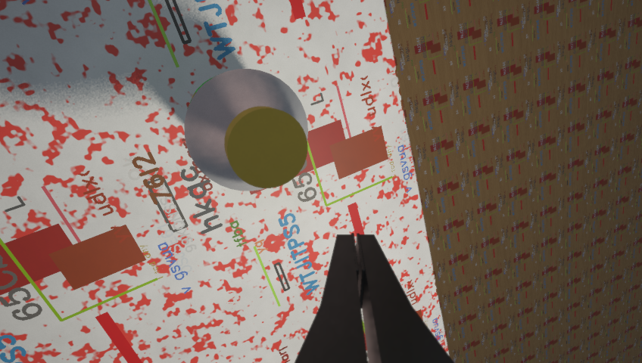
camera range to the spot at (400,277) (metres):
0.37
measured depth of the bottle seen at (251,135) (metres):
0.12
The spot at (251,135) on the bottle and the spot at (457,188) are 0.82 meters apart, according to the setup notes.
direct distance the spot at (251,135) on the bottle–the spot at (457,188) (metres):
0.82
